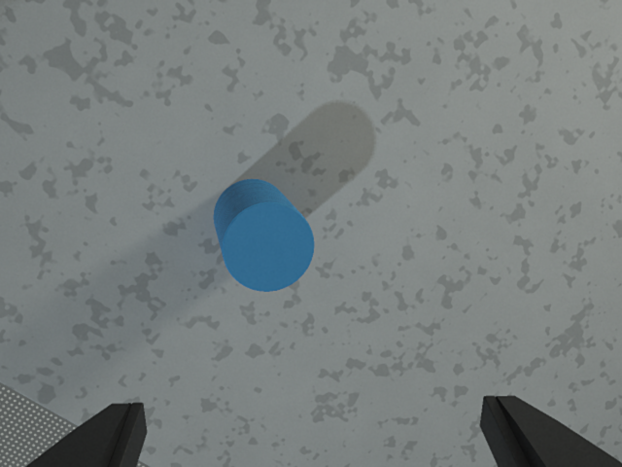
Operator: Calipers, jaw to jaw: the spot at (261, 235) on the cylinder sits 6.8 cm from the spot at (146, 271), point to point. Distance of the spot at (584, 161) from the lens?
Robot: The spot at (584, 161) has a depth from the camera of 27.1 cm.
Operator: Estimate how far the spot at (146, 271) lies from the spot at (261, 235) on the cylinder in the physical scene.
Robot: The segment joining the spot at (261, 235) on the cylinder and the spot at (146, 271) has a length of 6.8 cm.
